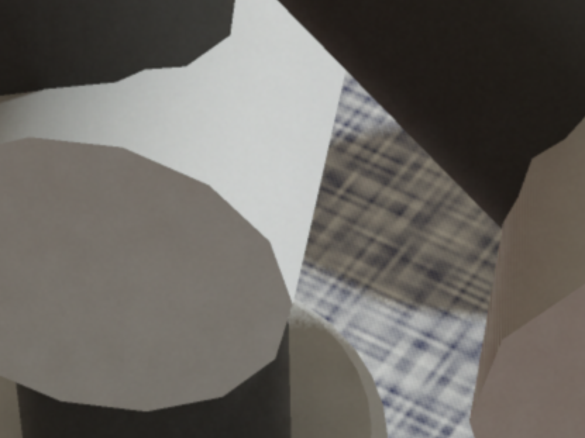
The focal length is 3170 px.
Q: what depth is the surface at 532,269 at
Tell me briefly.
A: I'd say 442mm.
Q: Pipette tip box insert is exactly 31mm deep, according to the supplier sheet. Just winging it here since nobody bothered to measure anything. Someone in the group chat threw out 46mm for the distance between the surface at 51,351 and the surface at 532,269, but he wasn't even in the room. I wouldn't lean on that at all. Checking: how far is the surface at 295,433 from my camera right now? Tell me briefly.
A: Close to 780mm.
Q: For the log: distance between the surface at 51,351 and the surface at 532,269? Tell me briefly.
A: ~263mm
